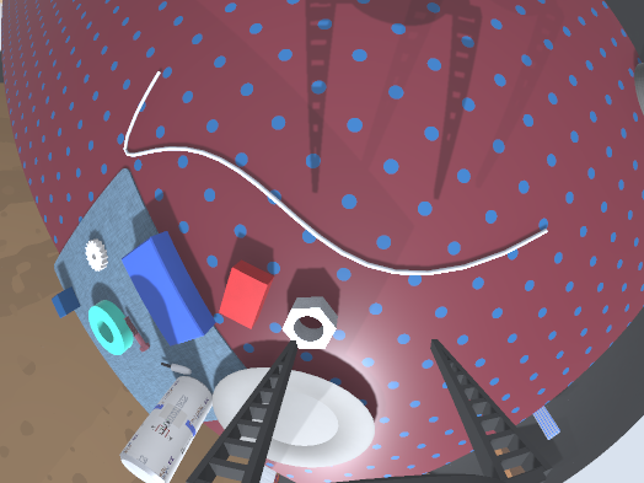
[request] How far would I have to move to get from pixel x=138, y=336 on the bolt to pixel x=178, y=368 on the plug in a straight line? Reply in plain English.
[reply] Straight-line distance, pixel x=138, y=336 on the bolt to pixel x=178, y=368 on the plug: 0.062 meters.
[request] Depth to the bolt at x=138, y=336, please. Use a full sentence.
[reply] The bolt at x=138, y=336 is at a depth of 0.259 meters.
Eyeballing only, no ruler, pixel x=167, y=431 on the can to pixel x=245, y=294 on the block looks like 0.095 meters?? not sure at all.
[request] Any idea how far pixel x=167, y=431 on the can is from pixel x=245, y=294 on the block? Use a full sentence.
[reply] Measured in 3D, the distance from pixel x=167, y=431 on the can to pixel x=245, y=294 on the block is 0.166 meters.
